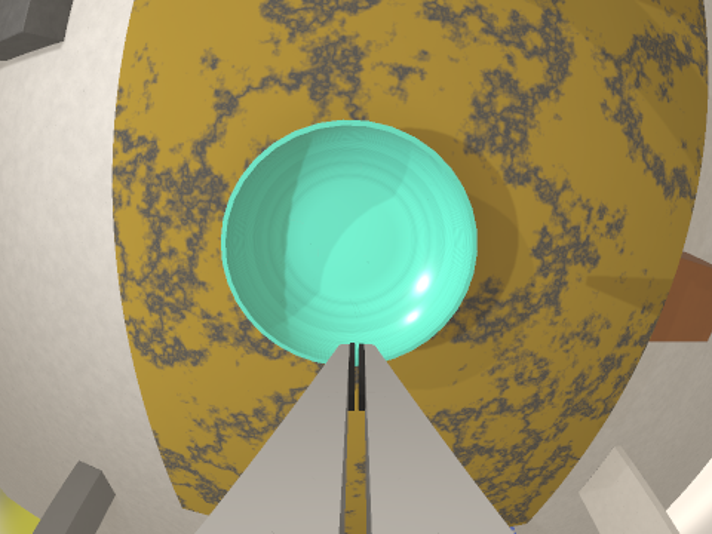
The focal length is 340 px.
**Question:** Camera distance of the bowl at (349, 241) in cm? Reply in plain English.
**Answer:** The camera is separated from the bowl at (349, 241) by 21.8 cm.

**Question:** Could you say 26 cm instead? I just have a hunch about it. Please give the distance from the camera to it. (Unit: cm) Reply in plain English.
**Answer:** The camera is separated from the bowl at (349, 241) by 21.8 cm.

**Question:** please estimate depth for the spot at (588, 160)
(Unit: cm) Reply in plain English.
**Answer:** Along the camera's viewing axis, the spot at (588, 160) is 20.3 cm out.

